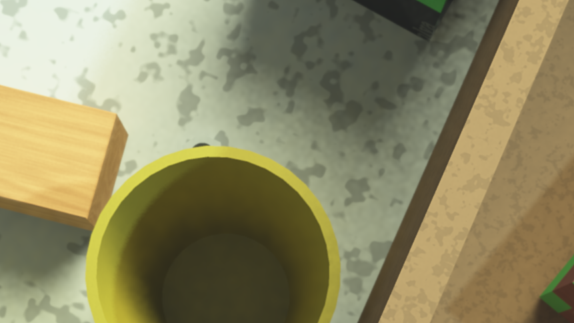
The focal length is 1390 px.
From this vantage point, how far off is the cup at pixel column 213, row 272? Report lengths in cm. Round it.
46
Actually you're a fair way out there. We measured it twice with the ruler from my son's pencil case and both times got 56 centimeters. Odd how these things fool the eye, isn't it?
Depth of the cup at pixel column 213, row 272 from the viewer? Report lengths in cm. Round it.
56
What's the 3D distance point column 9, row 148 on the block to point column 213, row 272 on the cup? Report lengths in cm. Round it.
10
